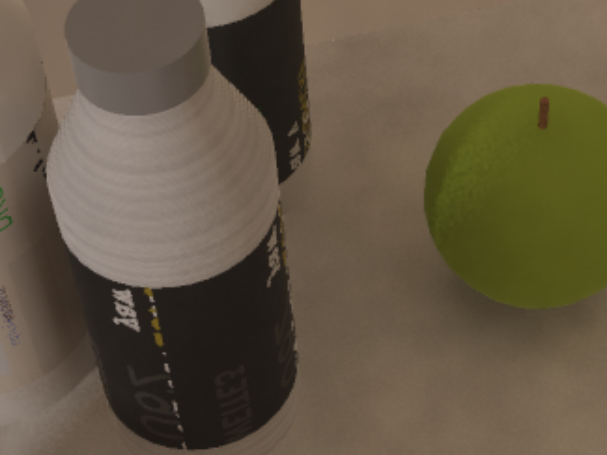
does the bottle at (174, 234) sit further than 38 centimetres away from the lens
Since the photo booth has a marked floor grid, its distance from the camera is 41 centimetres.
Yep.

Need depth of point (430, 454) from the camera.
About 50 centimetres.

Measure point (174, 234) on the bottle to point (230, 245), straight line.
About 1.7 centimetres.

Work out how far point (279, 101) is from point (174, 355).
About 10.6 centimetres.

